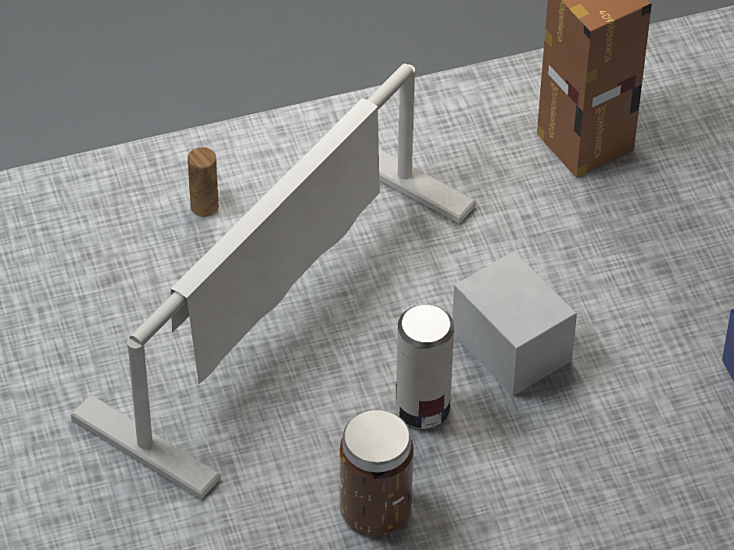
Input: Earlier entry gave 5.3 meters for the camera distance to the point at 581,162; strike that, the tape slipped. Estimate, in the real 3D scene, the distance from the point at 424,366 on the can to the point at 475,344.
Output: 0.13 meters
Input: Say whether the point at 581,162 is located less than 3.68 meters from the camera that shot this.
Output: Yes
